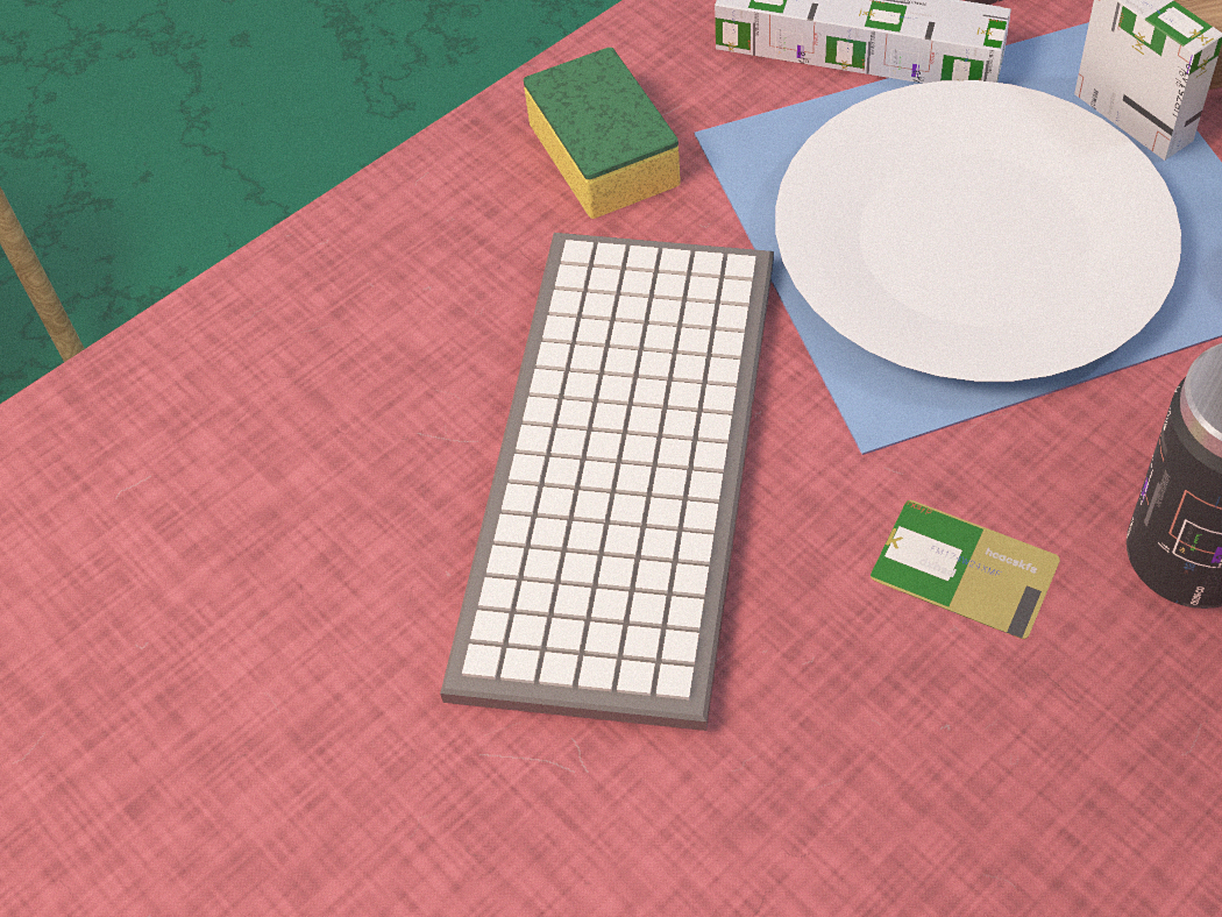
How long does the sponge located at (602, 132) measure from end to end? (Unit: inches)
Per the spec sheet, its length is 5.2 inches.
It's 5.2 inches long.
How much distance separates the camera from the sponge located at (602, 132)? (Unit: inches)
The camera is 51.3 inches from the sponge located at (602, 132).
